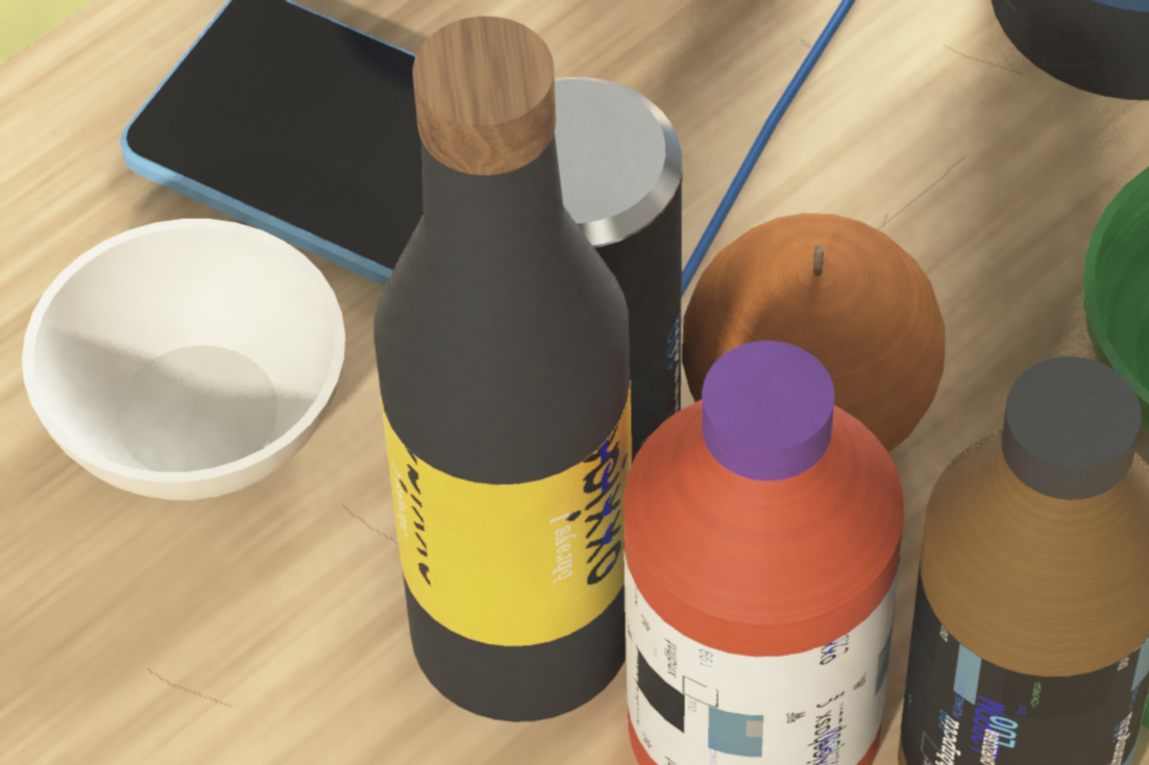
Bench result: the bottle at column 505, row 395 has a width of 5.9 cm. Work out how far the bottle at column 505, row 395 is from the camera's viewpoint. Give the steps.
Real size = 5.9 cm (given)
Edge pixels: (377, 372), (629, 365)
Apparent size = √((629 − 377)² + (372 − 365)²) = 252 px
Focal length ≈ 3460 px
Depth = focal length × real size ÷ apparent size = 3460 × 5.9 ÷ 252 = 81.0 cm
